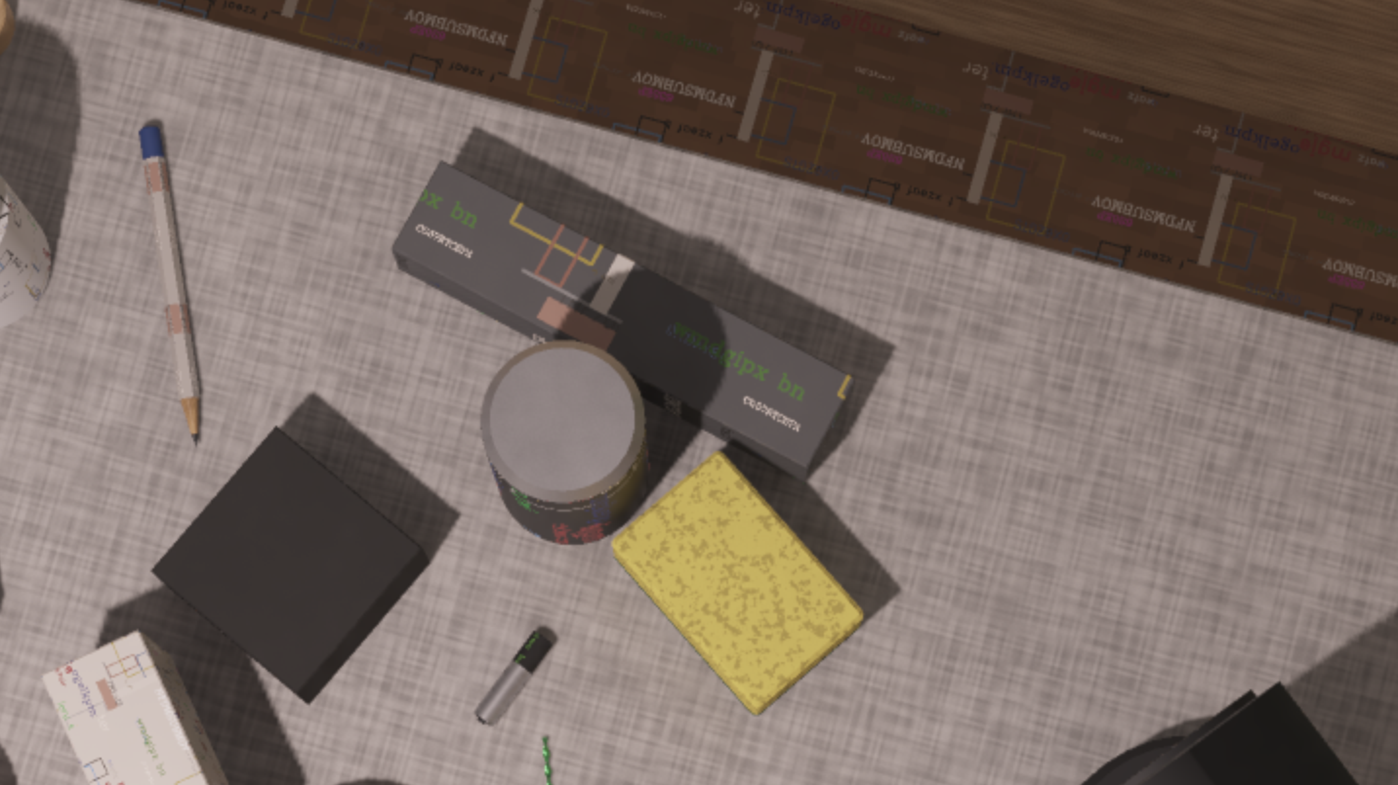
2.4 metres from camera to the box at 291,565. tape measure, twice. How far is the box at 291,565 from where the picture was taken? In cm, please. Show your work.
Depth ≈ 240.0 cm (as stated)
No estimate is needed, so the answer is 240.0 cm.
